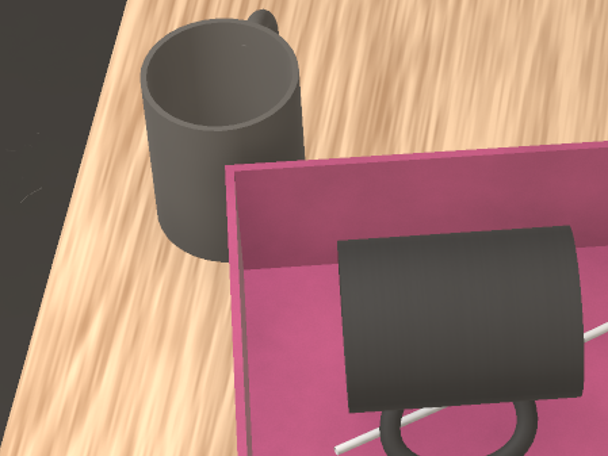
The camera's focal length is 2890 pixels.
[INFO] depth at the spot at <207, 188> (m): 1.4
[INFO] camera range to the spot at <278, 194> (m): 1.4
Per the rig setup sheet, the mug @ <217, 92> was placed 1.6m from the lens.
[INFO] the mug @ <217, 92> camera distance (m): 1.6
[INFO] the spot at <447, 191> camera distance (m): 1.54
